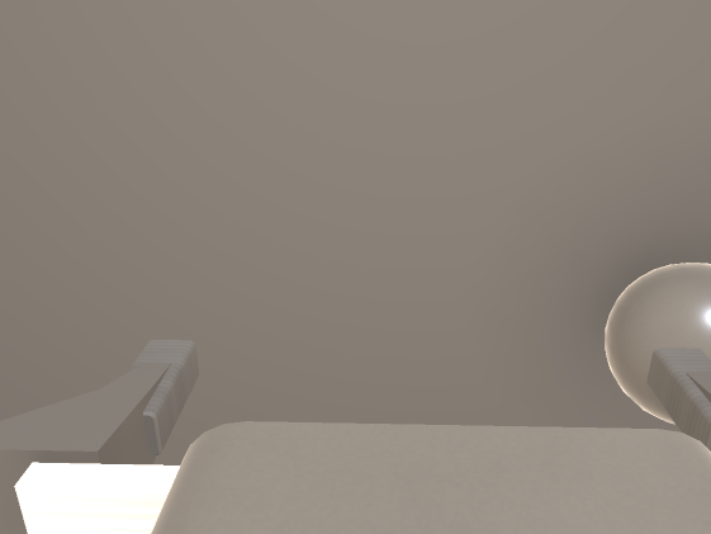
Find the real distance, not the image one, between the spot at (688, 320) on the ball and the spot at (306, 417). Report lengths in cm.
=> From the spot at (688, 320) on the ball to the spot at (306, 417) it is 12.1cm.
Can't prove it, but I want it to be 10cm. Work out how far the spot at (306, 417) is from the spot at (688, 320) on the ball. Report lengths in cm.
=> Going straight from the spot at (688, 320) on the ball to the spot at (306, 417) covers 12.1cm.
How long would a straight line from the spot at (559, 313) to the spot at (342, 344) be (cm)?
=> The 3D distance between the spot at (559, 313) and the spot at (342, 344) comes to 6.7cm.
